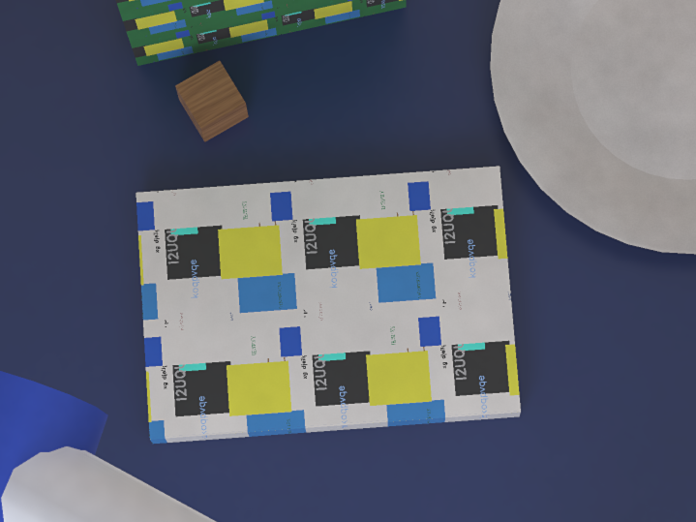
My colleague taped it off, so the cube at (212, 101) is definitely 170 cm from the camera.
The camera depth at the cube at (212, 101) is 170 cm.
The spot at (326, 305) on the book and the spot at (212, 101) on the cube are 16 cm apart.
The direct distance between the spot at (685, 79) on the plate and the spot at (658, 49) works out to 3 cm.
